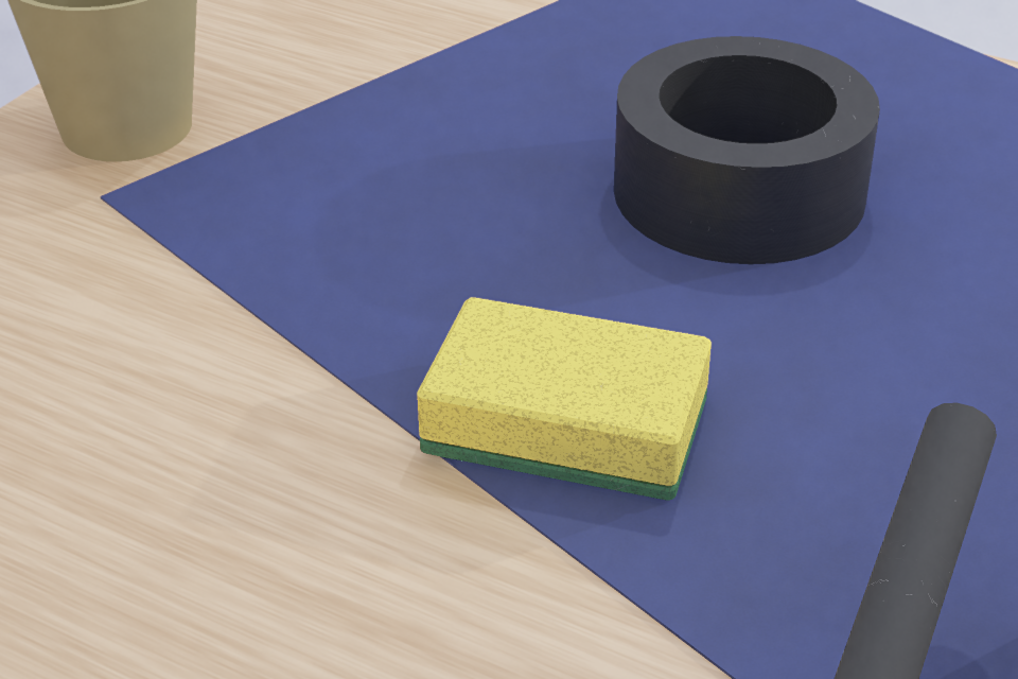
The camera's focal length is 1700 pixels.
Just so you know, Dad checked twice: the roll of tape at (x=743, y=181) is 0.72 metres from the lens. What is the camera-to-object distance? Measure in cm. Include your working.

Distance from the camera = 72.0 cm (from the question)
No estimate is needed, so the answer is 72.0 cm.
